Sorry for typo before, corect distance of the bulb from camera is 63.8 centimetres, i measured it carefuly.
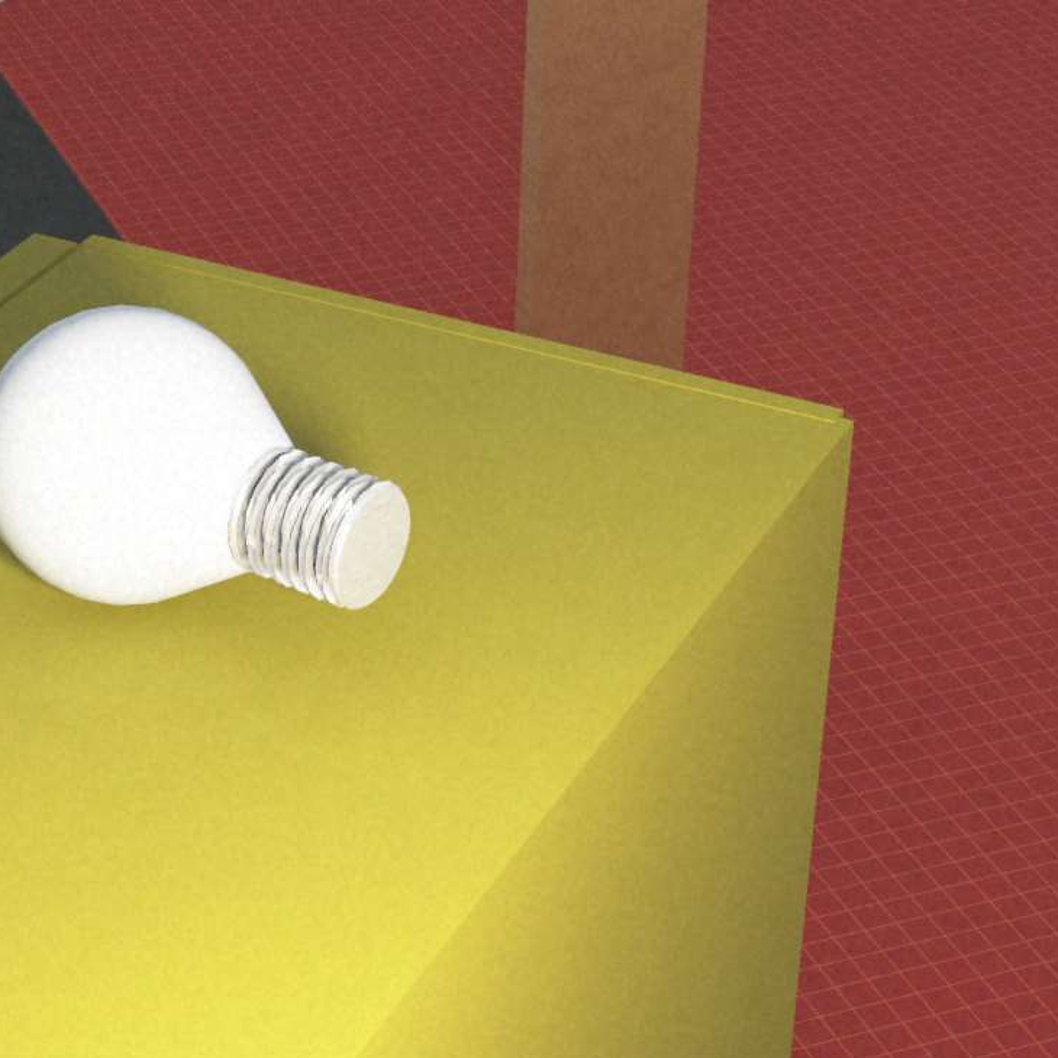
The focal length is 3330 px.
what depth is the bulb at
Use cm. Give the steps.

Depth = 63.8 cm, as given
So the depth is 63.8 cm.
